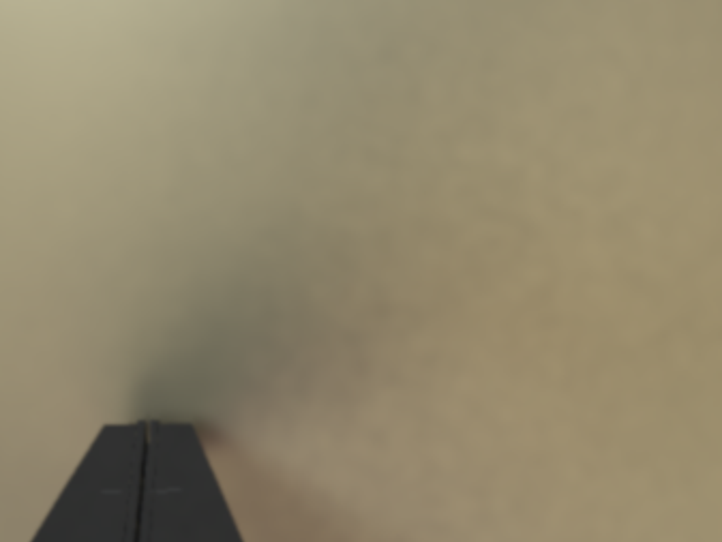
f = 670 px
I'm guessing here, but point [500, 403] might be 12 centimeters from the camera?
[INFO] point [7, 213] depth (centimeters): 9
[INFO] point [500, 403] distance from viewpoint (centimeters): 11
